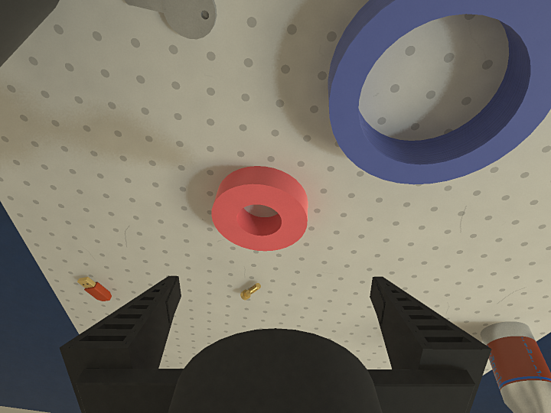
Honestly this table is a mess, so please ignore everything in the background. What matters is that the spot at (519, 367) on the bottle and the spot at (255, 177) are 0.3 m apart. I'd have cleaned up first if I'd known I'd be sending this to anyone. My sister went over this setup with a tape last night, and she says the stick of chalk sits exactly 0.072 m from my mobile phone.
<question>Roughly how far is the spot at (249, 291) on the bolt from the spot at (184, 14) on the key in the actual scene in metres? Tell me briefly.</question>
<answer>0.241 m</answer>
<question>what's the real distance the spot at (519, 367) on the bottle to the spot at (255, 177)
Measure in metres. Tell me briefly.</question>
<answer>It comes to 0.3 m.</answer>
